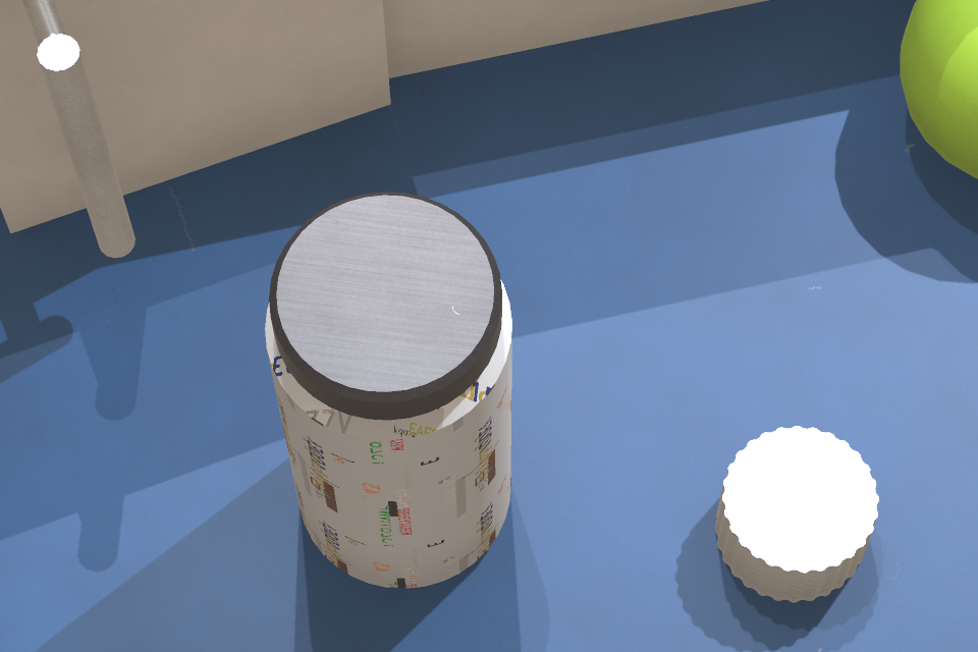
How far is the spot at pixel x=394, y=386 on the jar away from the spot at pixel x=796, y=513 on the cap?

0.158 m

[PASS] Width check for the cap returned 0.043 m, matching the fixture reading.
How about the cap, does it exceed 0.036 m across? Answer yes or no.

yes

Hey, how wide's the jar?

0.06 m

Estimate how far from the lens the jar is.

0.607 m

